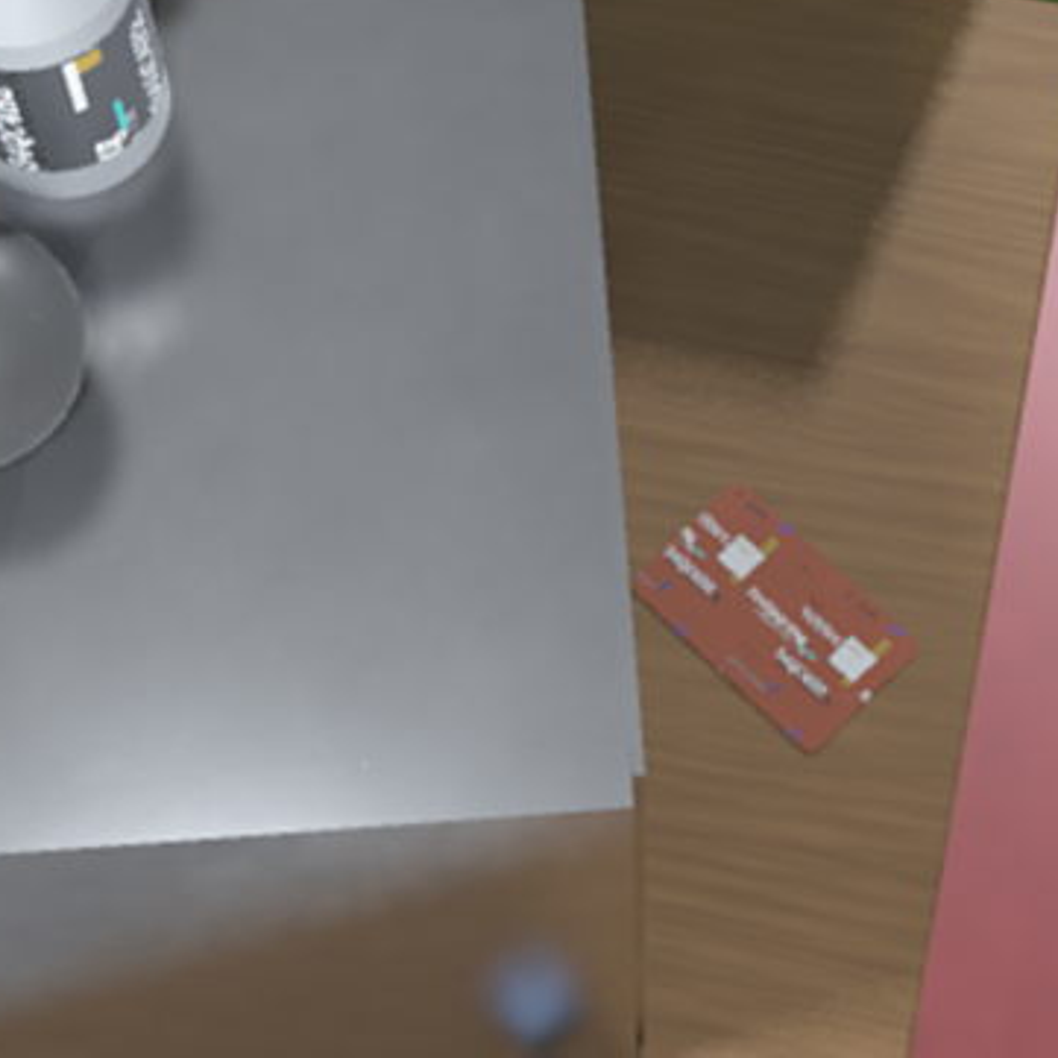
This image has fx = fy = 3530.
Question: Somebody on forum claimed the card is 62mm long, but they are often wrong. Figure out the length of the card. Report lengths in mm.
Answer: approx. 86mm

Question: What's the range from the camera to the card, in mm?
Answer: approx. 1190mm

